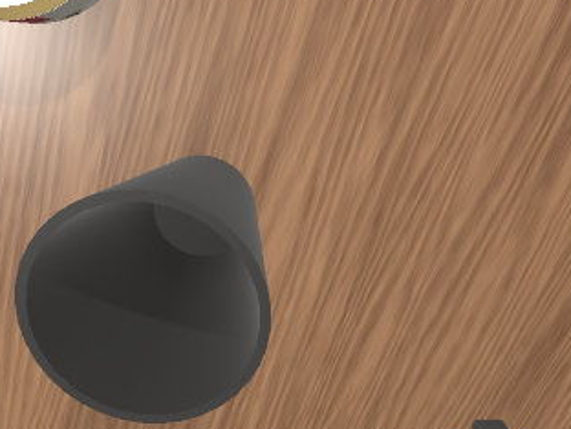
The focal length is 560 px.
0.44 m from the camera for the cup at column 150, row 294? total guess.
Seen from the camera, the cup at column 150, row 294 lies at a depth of 0.212 m.
